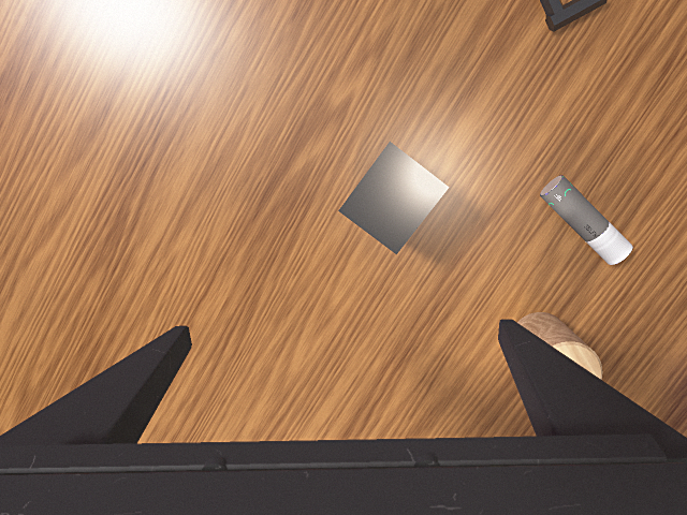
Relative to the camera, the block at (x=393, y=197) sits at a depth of 0.207 metres.
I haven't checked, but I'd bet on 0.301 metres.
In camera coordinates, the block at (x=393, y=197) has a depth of 0.207 metres.
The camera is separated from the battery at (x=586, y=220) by 0.23 metres.
